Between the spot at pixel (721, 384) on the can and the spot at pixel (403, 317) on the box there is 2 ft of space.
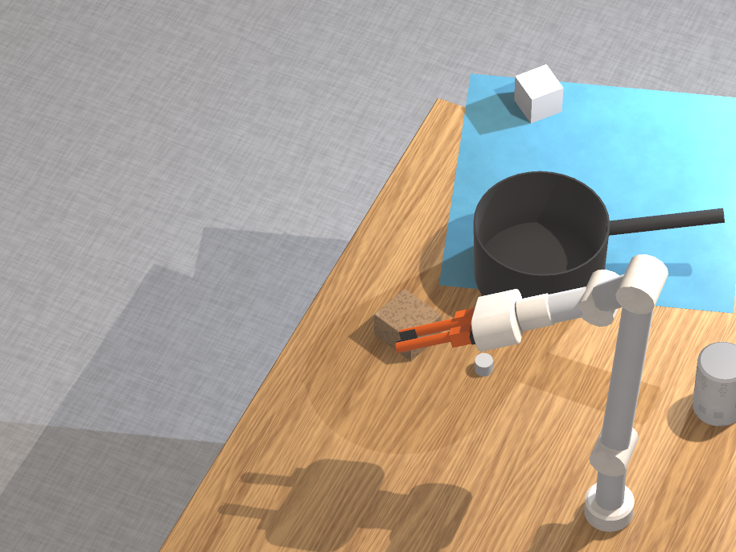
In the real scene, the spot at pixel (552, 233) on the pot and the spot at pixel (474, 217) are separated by 0.7 ft, point to point.
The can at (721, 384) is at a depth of 18.9 ft.
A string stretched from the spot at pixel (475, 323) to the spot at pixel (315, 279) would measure 6.1 ft.
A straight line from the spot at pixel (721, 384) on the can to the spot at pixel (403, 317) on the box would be 2 ft long.
